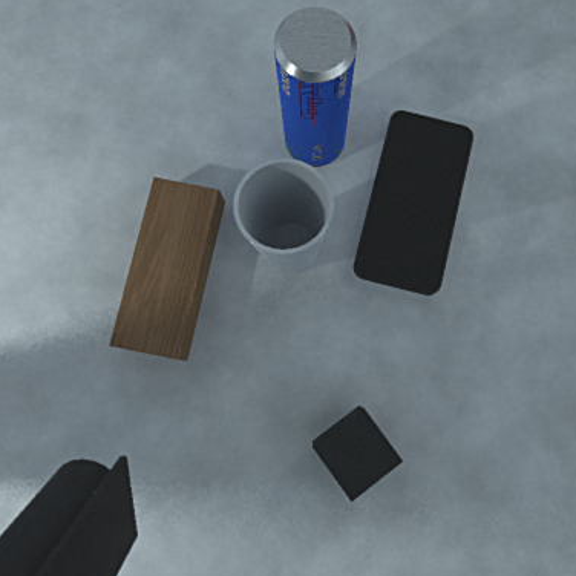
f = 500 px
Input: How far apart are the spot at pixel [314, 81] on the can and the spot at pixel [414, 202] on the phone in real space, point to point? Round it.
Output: 15 centimeters
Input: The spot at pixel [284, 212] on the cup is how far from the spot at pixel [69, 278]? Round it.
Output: 19 centimeters
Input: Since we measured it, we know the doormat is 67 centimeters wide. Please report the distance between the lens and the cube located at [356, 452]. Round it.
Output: 35 centimeters
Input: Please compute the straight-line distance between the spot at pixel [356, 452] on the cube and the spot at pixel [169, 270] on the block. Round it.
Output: 20 centimeters
